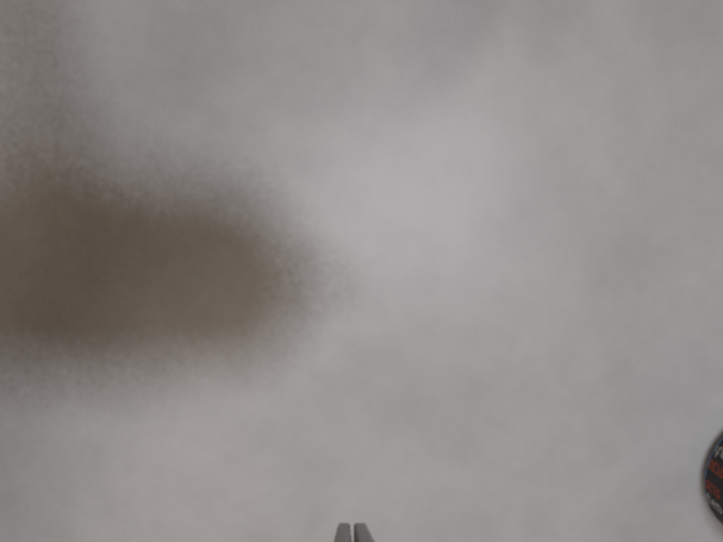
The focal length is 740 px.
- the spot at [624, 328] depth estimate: 383 mm.
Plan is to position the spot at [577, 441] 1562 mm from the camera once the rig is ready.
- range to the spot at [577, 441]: 394 mm.
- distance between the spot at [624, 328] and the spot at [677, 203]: 66 mm.
